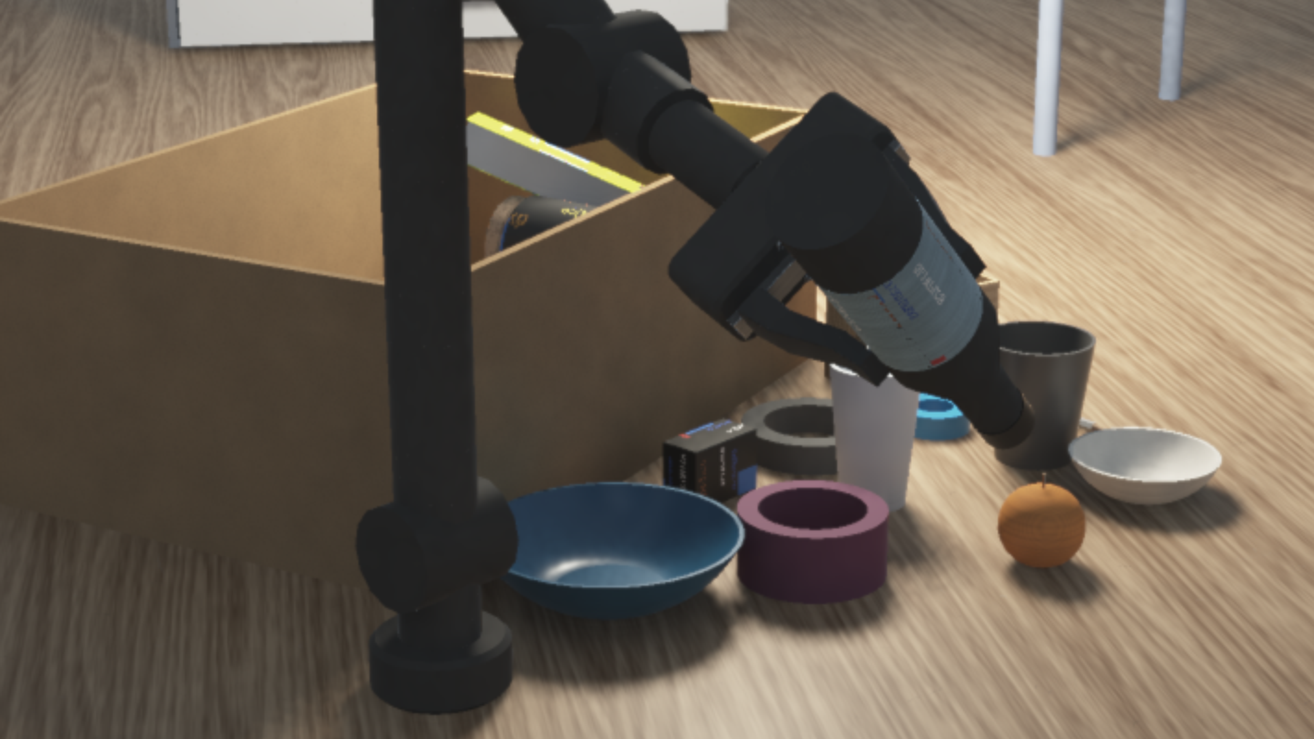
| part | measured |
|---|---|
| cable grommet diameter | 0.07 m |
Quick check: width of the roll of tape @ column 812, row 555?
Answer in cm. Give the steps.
Depth ≈ 156.8 cm
Endpoints: (743, 542), (886, 542)
Size in pixels = 886 − 743 = 143 px
Focal length ≈ 2320 px
Real size = depth × size in pixels / focal length = 156.8 × 143 / 2320 = 9.7 cm
